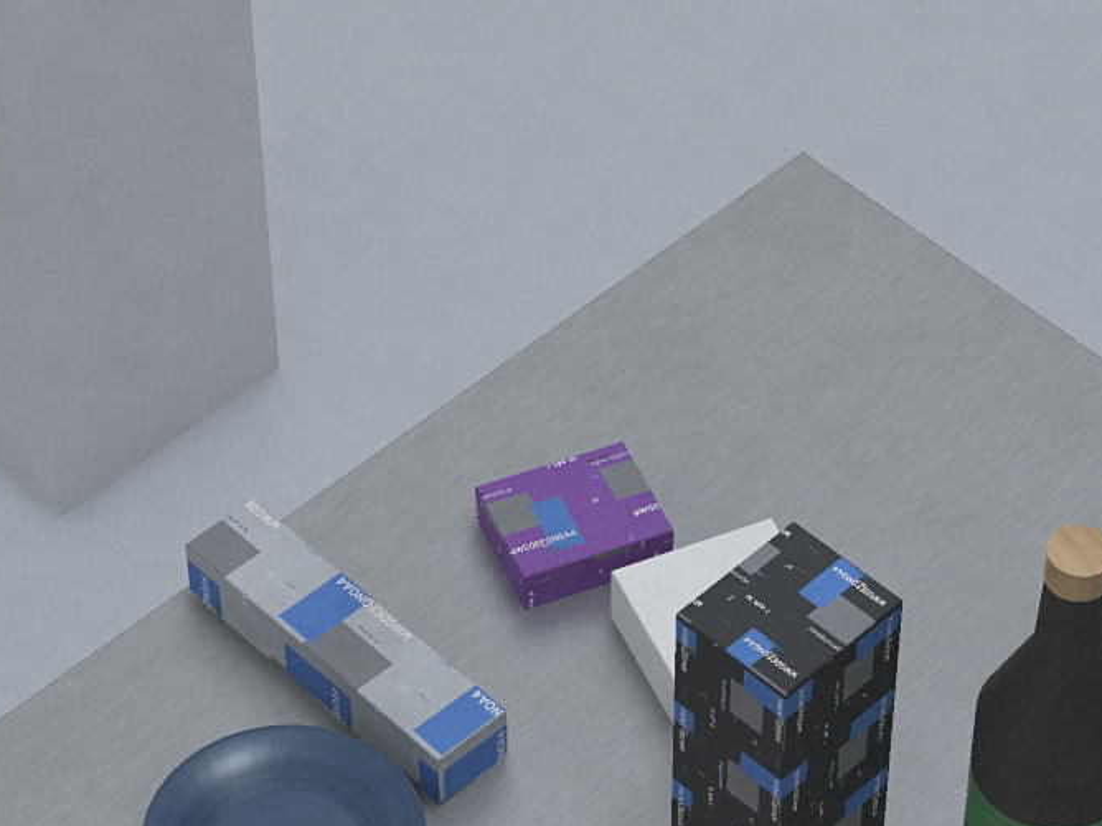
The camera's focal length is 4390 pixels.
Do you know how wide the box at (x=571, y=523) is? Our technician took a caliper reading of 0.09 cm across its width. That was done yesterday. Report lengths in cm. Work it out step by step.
0.09 cm can't be right, so I'll go by the picture.
Depth ≈ 228.9 cm
Edge pixels: (493, 550), (654, 499)
Size in pixels = √((654 - 493)² + (550 - 499)²) = 169 px
Physical size = depth · size in pixels / focal length = 228.9 · 169 / 4390 = 8.8 cm
